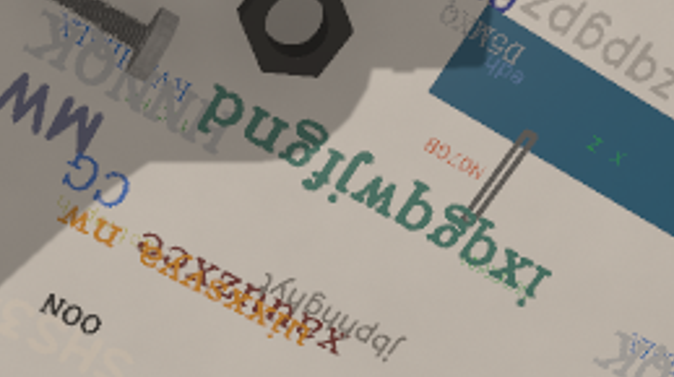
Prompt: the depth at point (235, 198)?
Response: 330 millimetres

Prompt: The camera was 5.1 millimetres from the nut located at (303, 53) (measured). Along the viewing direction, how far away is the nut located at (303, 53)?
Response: 5.1 millimetres can't be right. It looks like about 306 millimetres.

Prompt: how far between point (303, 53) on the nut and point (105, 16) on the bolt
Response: 52 millimetres

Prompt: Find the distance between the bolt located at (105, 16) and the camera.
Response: 294 millimetres

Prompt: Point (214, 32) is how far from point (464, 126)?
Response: 74 millimetres

